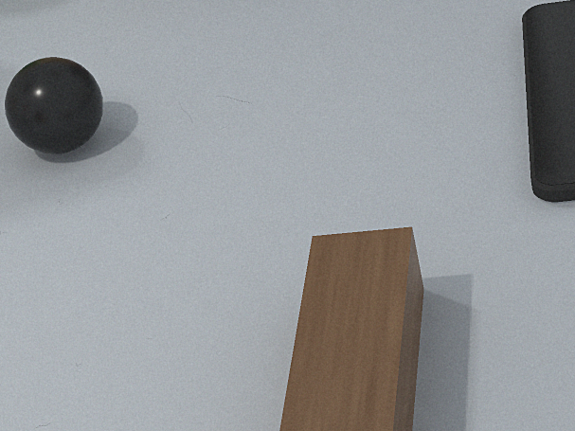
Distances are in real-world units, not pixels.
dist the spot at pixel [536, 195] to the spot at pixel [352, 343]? 0.135 meters
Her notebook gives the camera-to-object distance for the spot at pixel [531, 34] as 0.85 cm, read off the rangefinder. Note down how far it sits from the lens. About 0.85 meters, going by the photo. Is 0.85 cm a typo?
